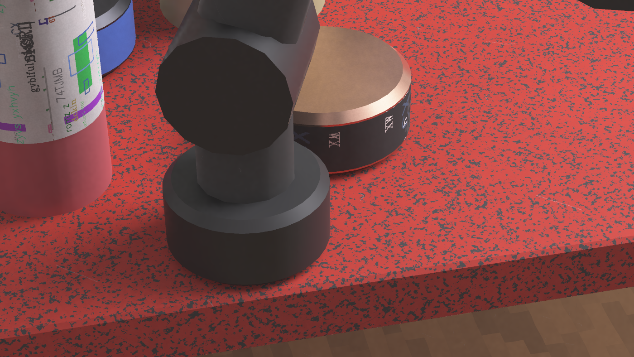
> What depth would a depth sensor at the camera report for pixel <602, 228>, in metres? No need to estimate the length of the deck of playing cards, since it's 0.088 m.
0.643
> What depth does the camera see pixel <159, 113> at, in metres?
0.72
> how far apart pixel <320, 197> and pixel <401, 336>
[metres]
1.309
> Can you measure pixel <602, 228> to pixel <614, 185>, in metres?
0.034
